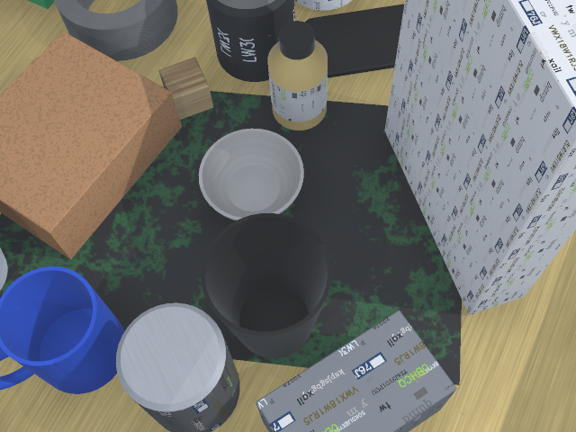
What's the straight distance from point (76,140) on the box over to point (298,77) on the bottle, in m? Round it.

0.19 m

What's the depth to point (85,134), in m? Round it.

0.63 m

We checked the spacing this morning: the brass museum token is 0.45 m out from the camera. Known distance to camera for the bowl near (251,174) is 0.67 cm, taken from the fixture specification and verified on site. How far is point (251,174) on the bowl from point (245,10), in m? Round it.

0.14 m

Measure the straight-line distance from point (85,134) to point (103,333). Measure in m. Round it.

0.18 m

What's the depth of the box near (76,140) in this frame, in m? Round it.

0.63 m

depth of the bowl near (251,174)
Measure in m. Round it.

0.67 cm can't be right. It looks like about 0.67 m.

